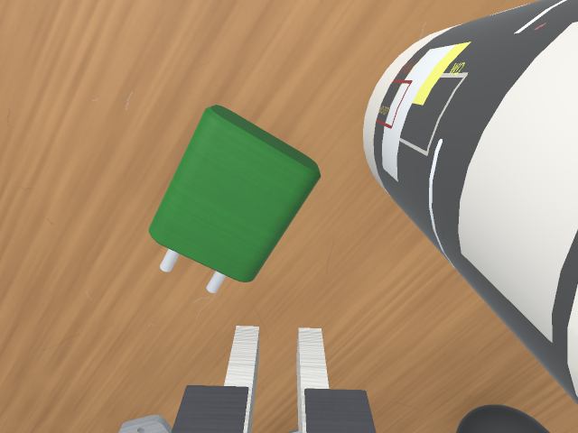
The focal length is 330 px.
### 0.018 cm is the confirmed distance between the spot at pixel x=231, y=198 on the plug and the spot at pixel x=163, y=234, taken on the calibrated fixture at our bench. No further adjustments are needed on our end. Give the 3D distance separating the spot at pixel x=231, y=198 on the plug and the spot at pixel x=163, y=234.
That 0.018 cm doesn't fit this picture. I'd estimate 2.6 cm.

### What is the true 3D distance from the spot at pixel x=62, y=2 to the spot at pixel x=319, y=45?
7.9 cm.

